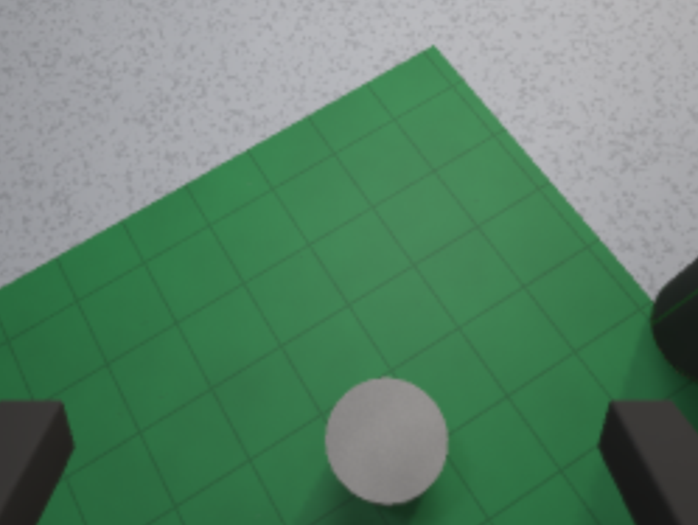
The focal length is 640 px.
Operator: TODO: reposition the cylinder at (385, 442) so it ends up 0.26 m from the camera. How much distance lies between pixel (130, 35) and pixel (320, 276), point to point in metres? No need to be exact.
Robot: roughly 0.19 m
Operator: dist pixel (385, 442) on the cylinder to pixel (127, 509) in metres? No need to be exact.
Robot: My estimate is 0.13 m.
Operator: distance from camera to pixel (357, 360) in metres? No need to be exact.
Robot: It's about 0.29 m away.
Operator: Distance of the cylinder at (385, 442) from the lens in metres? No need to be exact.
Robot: Somewhere near 0.21 m.
